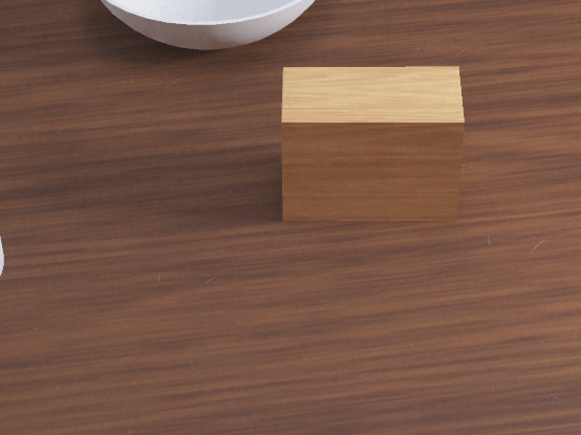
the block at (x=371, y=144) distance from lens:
830 mm
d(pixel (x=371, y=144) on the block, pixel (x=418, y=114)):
28 mm
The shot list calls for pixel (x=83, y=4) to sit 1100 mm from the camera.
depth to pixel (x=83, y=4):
1024 mm
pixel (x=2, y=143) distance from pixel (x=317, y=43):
205 mm
